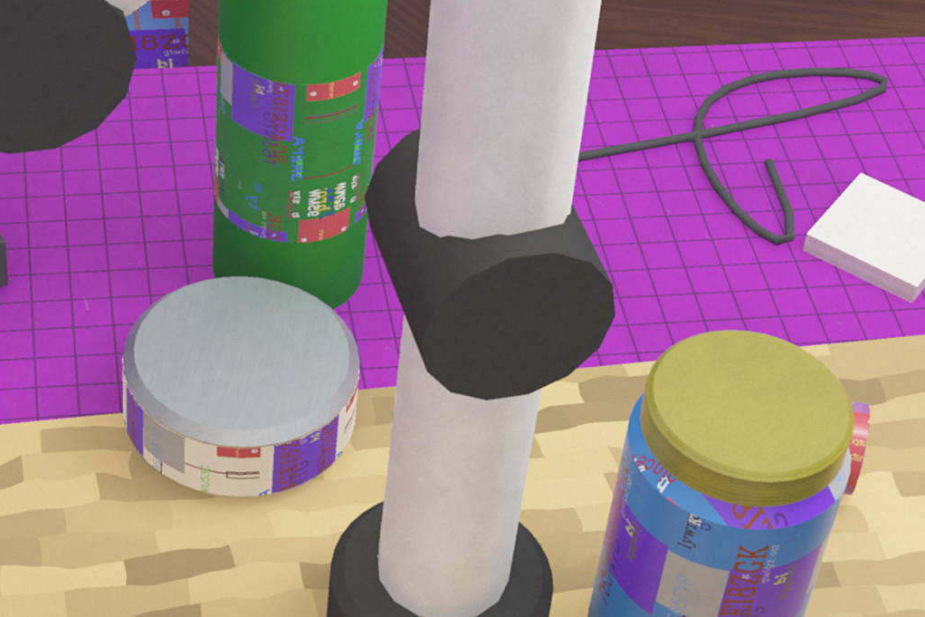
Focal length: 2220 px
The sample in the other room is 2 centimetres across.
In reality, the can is 8.3 centimetres wide.
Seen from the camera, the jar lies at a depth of 64.7 centimetres.
